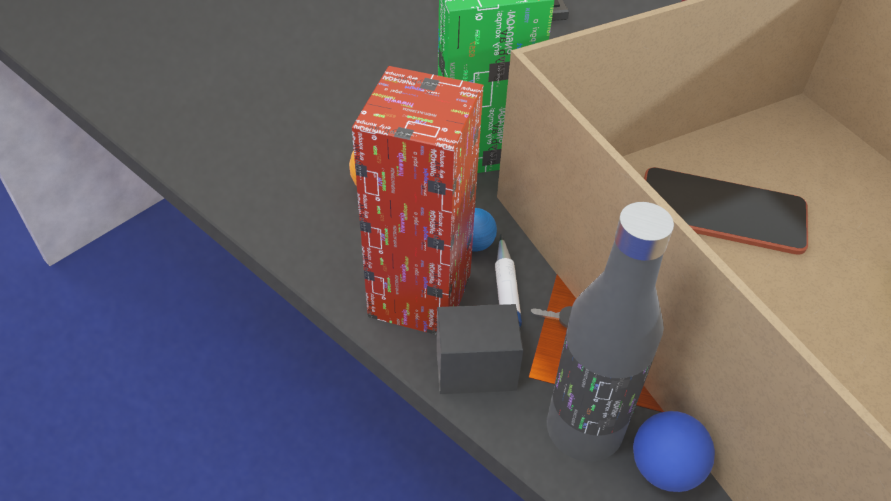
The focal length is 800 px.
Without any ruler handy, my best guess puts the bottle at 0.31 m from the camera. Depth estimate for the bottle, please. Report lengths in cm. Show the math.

True size ≈ 5.7 cm
Edges: (570, 316), (658, 345)
Size in the image = √((658 - 570)² + (345 - 316)²) = 93 px
Depth = focal length × true size / size in the image = 800 × 5.7 / 93 = 49.0 cm
